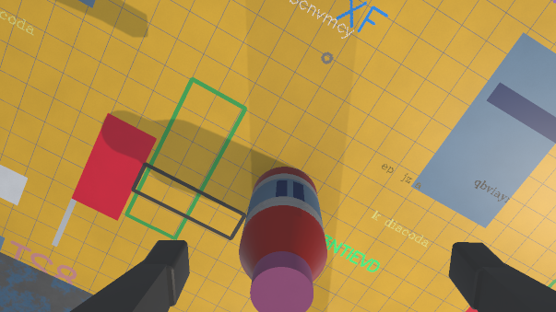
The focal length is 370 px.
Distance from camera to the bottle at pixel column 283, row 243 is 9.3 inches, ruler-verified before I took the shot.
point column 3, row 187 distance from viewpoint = 14.2 inches
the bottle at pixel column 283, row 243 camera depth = 9.3 inches
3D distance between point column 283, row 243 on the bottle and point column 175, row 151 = 6.2 inches
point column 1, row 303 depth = 56.4 inches
